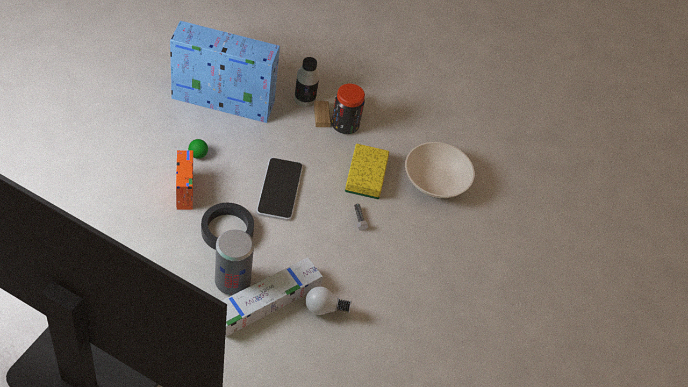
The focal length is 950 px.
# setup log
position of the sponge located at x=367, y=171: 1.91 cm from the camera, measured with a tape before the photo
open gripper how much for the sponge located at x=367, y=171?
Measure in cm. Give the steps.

1.91 cm can't be right, so I'll go by the picture.
Distance from the camera ~ 191.3 cm
Endpoints: (349, 167), (384, 175)
Span in pixels = sqrt((384 - 349)**2 + (175 - 167)**2) = 36 px
Real span = distance from the camera * span in pixels / focal length = 191.3 * 36 / 950 = 7.2 cm
